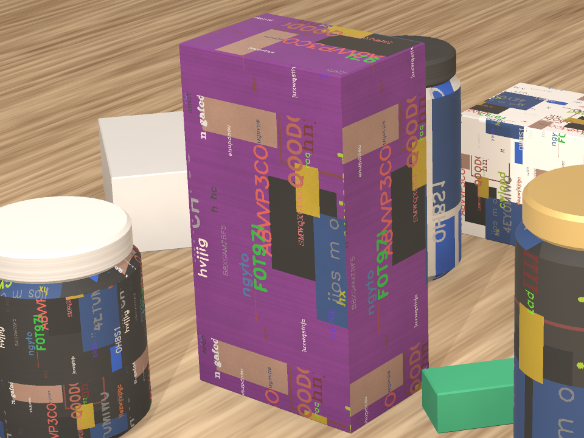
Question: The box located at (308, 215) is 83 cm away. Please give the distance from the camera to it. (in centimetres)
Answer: 83 centimetres

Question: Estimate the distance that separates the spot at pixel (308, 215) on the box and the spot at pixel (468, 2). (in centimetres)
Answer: about 76.9 centimetres

